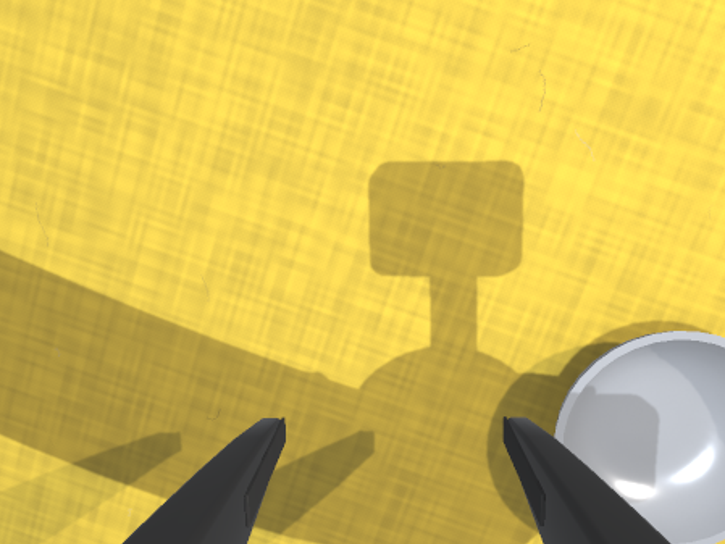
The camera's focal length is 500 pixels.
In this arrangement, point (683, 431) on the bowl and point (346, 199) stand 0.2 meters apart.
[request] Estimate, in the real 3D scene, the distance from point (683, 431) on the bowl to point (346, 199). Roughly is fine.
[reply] 0.2 meters
